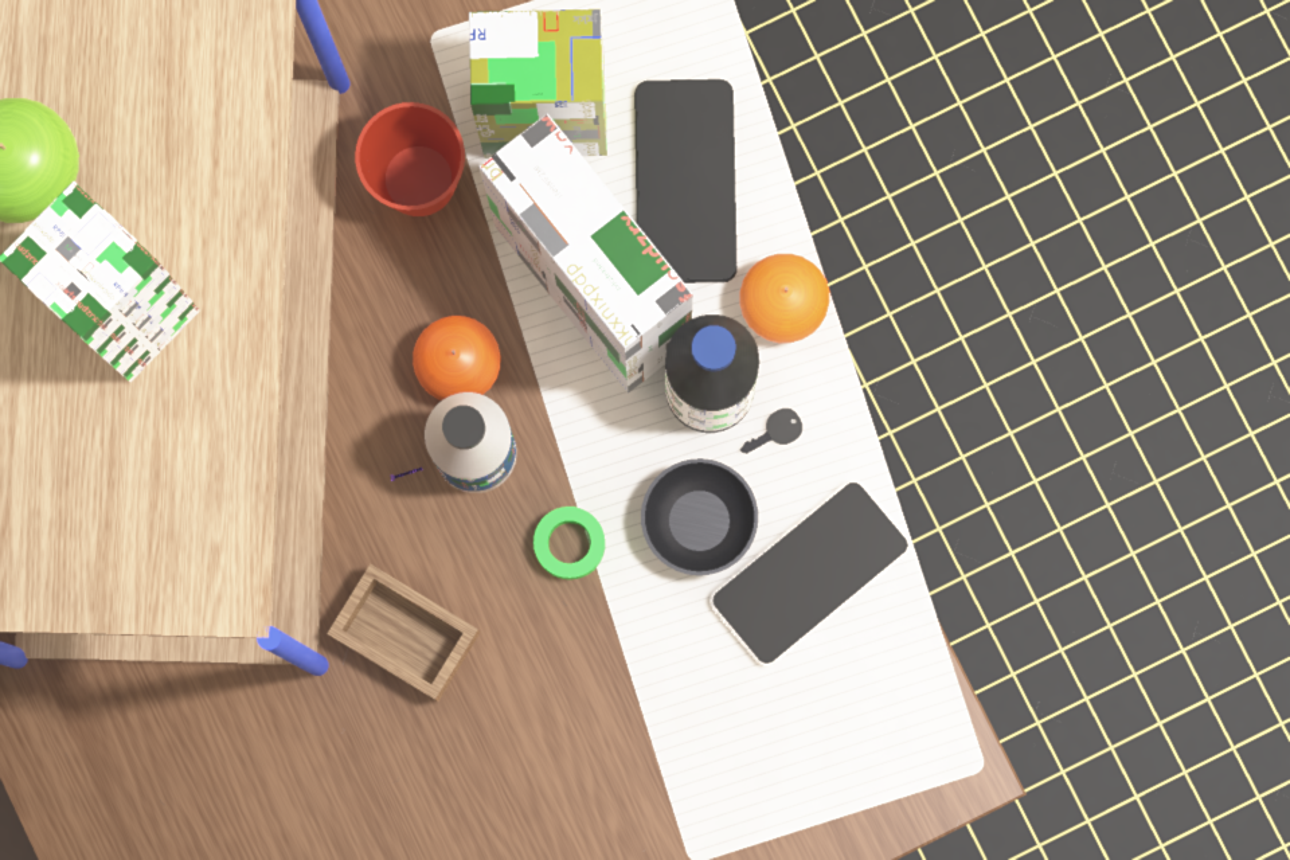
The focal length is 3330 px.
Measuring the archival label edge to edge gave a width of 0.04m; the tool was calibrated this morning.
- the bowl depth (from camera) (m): 2.47
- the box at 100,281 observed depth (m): 2
